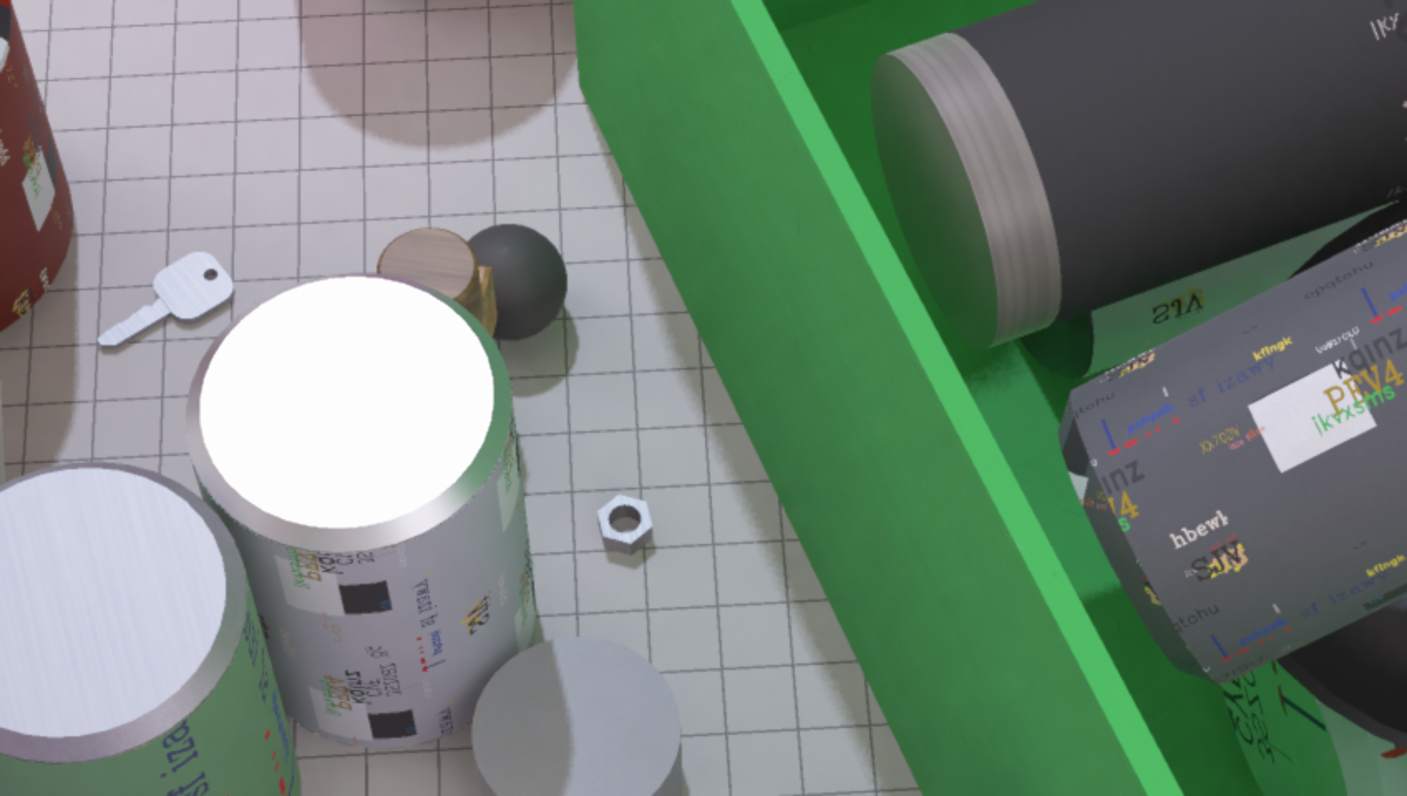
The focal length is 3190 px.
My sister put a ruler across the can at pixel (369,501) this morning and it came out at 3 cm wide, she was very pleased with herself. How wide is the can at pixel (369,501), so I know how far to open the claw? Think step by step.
Real size = 3.0 cm, as given
No estimate is needed, so the answer is 3.0 cm.
